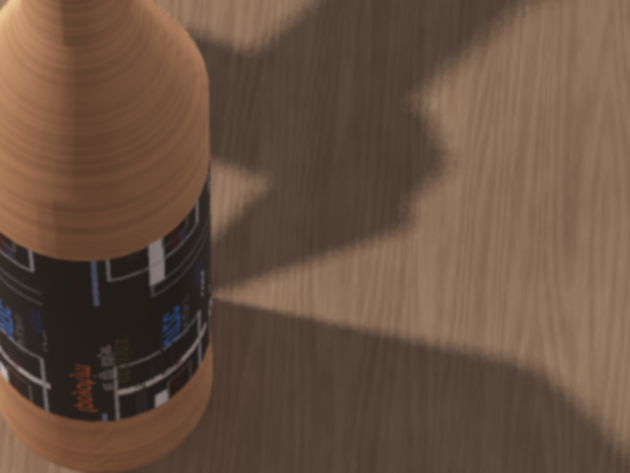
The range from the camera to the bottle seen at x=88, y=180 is 104.5 cm.
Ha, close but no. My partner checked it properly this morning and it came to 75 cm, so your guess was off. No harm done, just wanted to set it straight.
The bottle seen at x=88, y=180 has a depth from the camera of 75 cm.
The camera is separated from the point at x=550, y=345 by 89 cm.
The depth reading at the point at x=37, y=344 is 81.7 cm.
